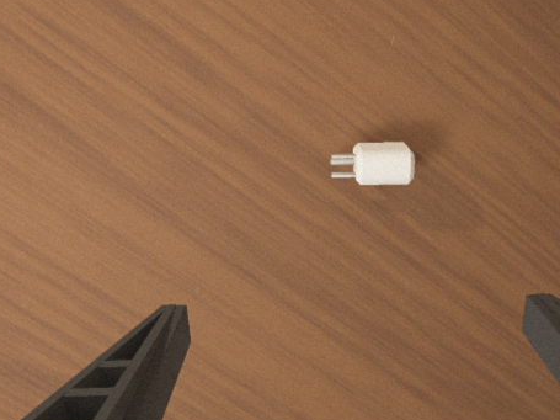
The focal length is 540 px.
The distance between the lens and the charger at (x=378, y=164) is 0.338m.
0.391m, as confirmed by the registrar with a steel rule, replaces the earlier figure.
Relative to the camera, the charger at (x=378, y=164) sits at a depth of 0.391m.
